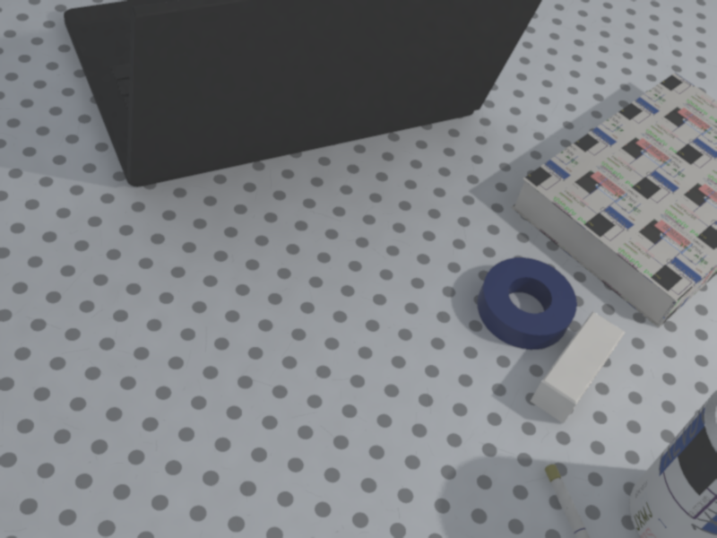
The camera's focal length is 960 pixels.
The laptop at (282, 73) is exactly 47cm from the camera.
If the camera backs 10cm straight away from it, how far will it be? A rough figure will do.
Going by the figure you gave, it's 57cm.

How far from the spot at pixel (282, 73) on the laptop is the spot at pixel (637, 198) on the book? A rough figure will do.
Straight line: 21cm.

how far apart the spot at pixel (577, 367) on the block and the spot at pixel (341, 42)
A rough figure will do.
It comes to 19cm.

